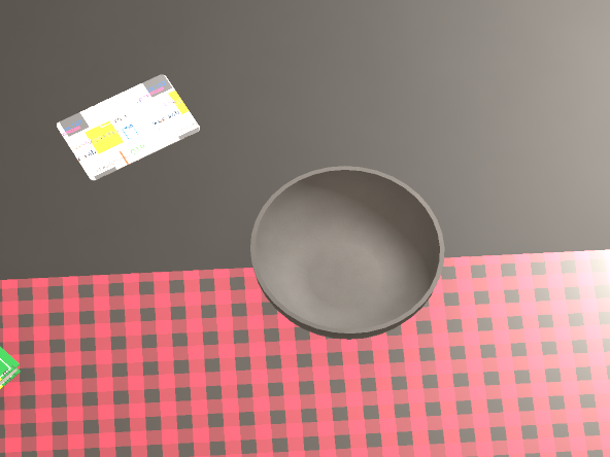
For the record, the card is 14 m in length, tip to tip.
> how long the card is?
That 14 m doesn't fit this picture. I'd estimate 0.08 m.
